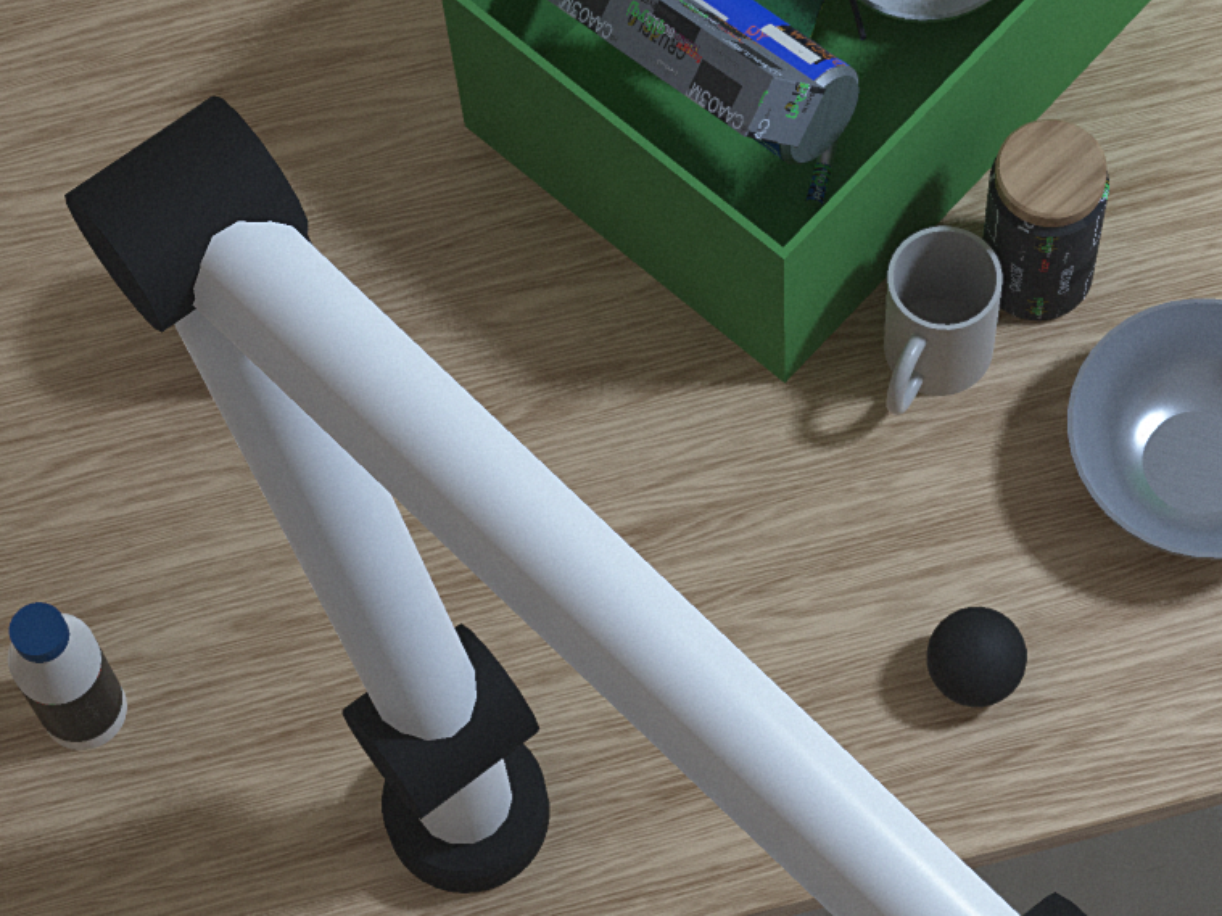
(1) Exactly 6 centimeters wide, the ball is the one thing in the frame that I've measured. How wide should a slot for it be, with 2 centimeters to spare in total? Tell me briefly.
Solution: That comes to 8 centimeters.
